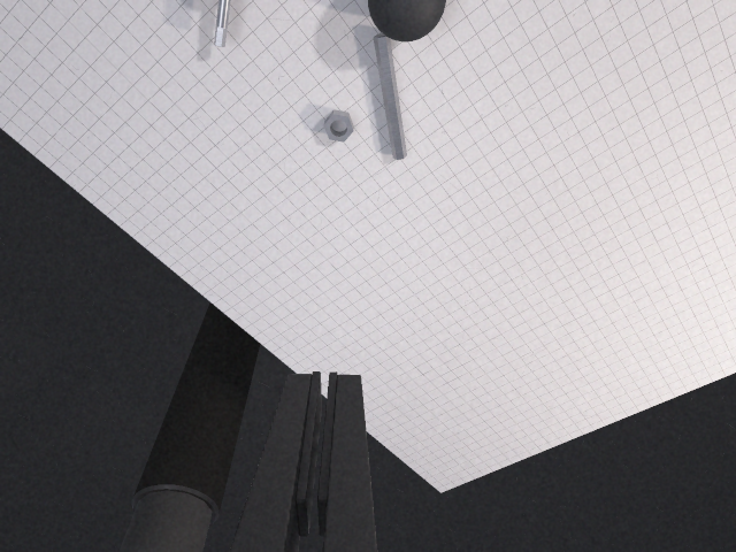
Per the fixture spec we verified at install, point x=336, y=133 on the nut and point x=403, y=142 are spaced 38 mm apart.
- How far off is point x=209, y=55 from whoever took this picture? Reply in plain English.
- Point x=209, y=55 sits 270 mm from the camera.
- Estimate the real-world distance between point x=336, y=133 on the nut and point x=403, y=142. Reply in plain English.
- Taking depth into account, point x=336, y=133 on the nut and point x=403, y=142 are 38 mm apart.
